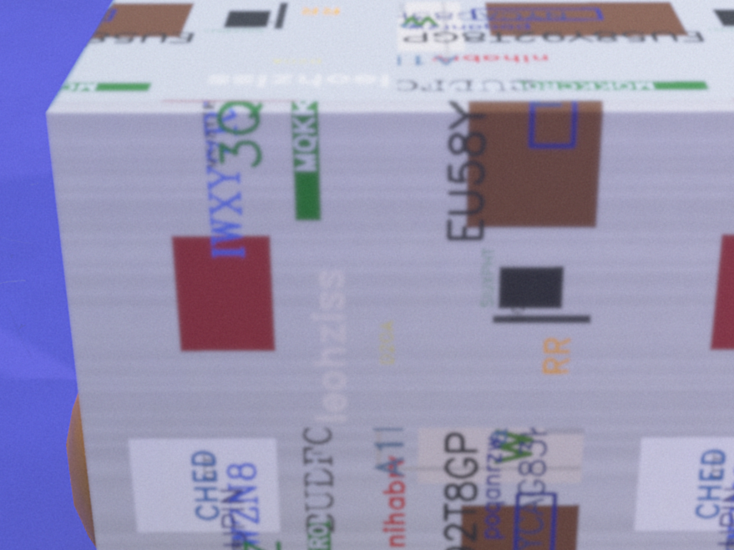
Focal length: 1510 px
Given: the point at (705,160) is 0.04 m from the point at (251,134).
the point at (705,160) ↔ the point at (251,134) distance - 0.04 m
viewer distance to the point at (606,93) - 0.13 m
